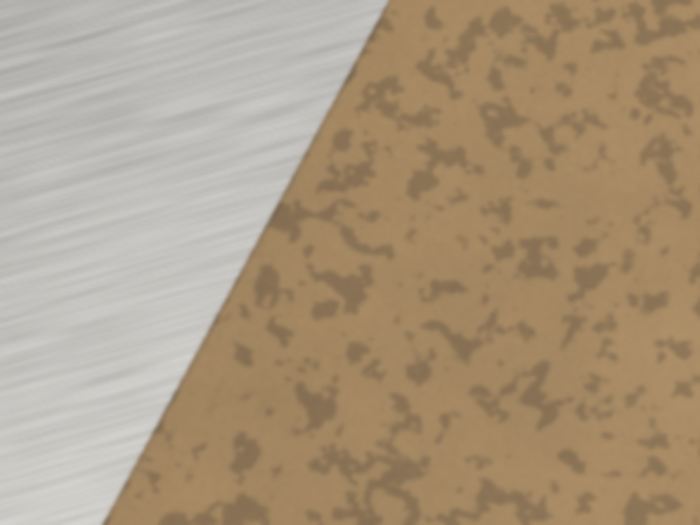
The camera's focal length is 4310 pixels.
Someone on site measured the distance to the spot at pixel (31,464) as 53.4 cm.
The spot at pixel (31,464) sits 53.4 cm from the camera.
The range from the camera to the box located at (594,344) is 50.5 cm.
